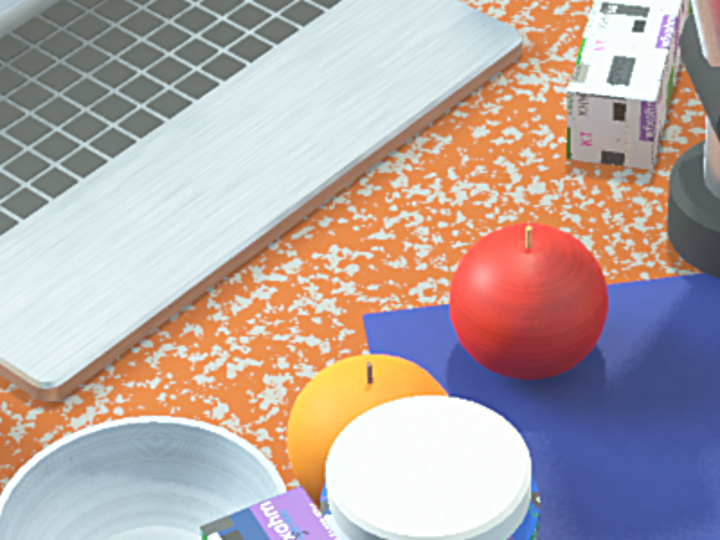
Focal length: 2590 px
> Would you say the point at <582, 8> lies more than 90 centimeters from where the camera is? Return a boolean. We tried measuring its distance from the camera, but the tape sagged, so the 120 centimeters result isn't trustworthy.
true
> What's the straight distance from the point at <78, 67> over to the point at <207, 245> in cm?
15.2 centimeters
